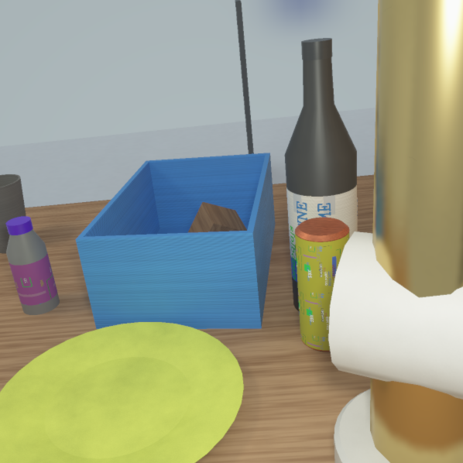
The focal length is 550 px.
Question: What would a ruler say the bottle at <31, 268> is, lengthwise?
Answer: 12.9 cm.

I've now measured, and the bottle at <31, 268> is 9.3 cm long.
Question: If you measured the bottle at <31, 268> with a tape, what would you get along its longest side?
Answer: 9.3 cm.

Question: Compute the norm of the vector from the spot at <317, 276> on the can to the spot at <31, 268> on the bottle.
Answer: 26.2 cm.

